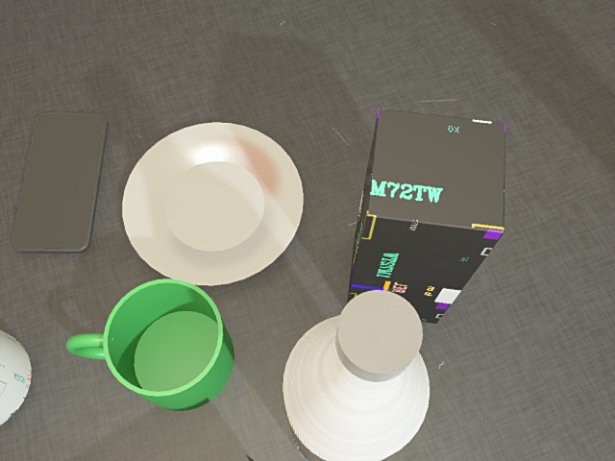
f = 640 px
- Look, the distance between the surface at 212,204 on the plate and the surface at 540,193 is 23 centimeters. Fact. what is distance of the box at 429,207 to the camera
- 27.5 centimeters.
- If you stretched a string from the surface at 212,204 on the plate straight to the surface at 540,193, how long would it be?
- 23 centimeters.
